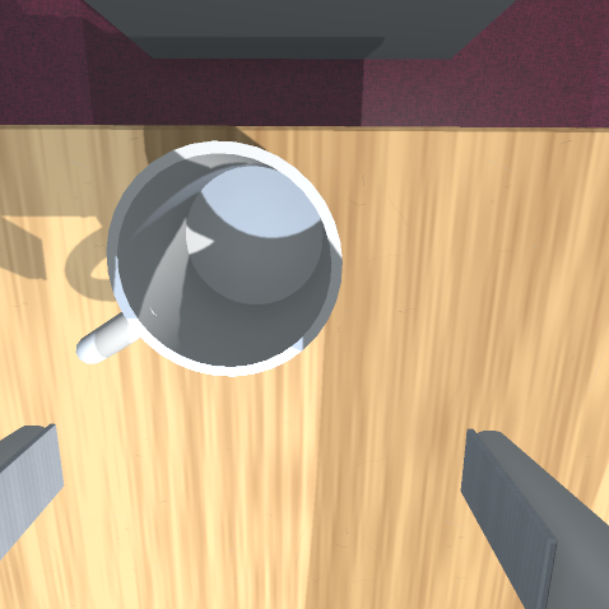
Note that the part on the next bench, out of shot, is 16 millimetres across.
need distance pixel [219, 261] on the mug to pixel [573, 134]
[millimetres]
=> approx. 156 millimetres
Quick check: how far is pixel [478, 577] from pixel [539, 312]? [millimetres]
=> approx. 151 millimetres
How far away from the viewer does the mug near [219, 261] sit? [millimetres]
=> approx. 198 millimetres
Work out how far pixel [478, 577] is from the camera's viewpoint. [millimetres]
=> approx. 245 millimetres
